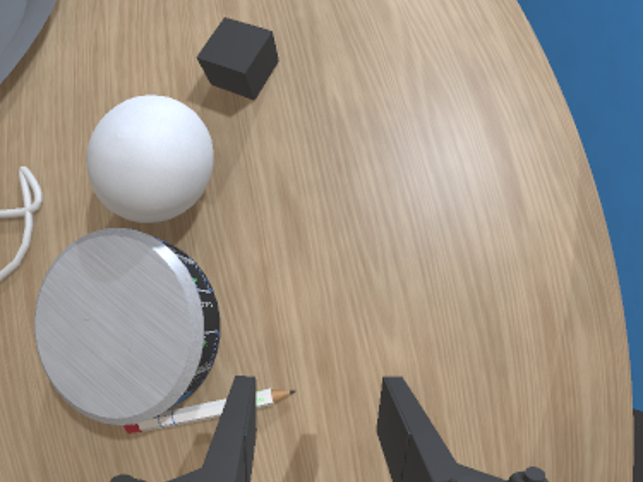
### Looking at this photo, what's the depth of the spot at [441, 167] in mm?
around 199 millimeters

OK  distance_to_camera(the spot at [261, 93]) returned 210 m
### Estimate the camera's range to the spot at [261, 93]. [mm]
Roughly 207 millimeters. The 210 m figure must have the wrong number or unit.

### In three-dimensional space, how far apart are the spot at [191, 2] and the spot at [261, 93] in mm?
around 84 millimeters

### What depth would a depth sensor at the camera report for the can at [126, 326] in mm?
around 153 millimeters

